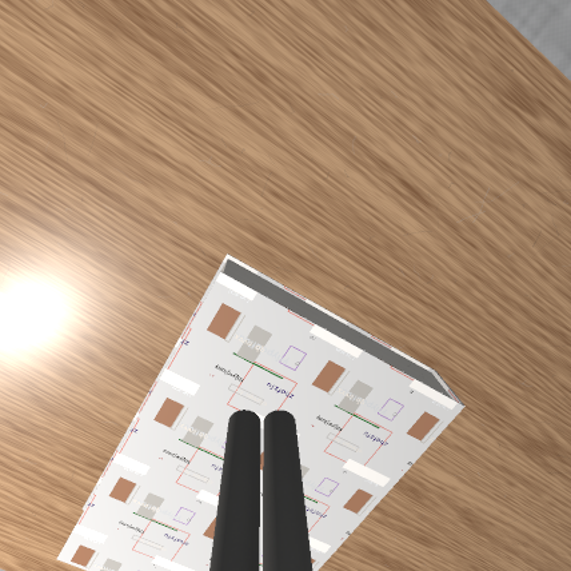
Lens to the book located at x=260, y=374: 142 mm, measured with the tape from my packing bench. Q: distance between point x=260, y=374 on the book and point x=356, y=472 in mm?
61
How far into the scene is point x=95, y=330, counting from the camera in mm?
161
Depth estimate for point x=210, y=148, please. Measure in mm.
142
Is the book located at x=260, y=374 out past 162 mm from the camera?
No.
